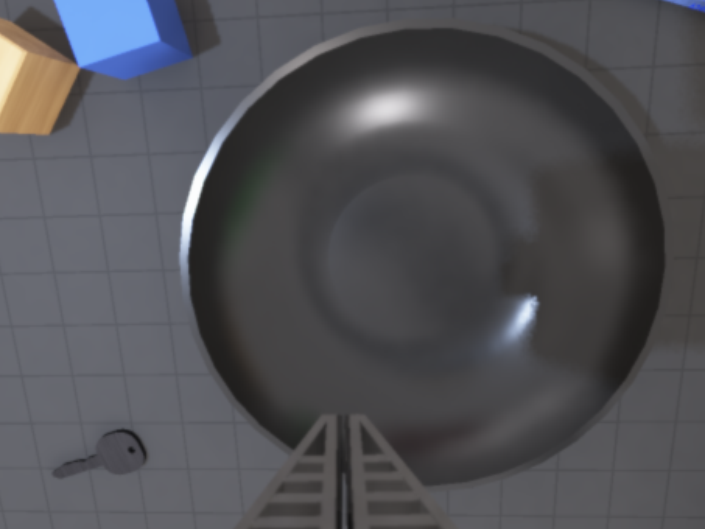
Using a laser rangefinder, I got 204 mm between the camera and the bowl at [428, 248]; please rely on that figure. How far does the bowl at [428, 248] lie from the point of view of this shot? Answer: The answer is 204 mm.
